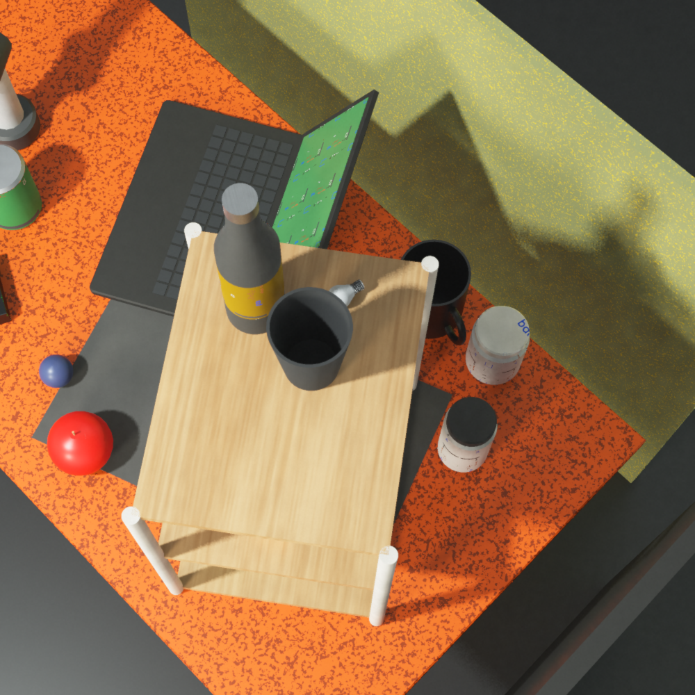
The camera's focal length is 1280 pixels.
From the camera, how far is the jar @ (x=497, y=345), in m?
The distance between the lens and the jar @ (x=497, y=345) is 1.55 m.

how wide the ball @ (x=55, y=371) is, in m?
The width of the ball @ (x=55, y=371) is 0.04 m.

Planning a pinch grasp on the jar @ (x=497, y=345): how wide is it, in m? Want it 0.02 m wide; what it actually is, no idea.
The physical width of the jar @ (x=497, y=345) comes out to 0.07 m.

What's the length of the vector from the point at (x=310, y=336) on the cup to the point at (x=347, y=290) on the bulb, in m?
A straight line from the point at (x=310, y=336) on the cup to the point at (x=347, y=290) on the bulb would be 0.06 m long.

